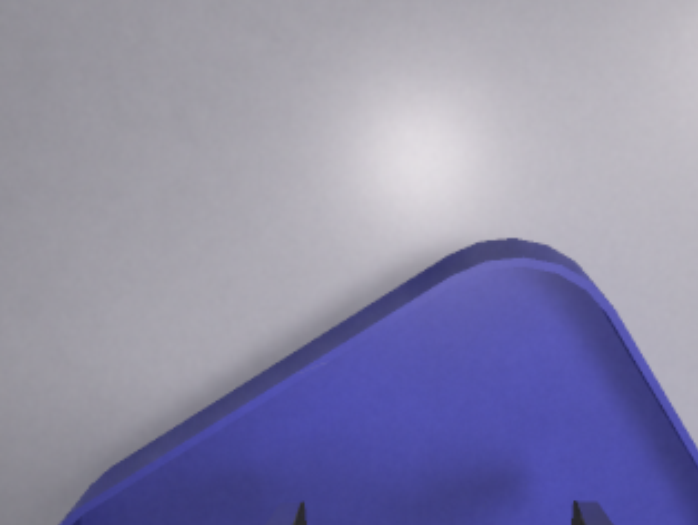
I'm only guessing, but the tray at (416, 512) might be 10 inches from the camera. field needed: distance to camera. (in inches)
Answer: 7 inches
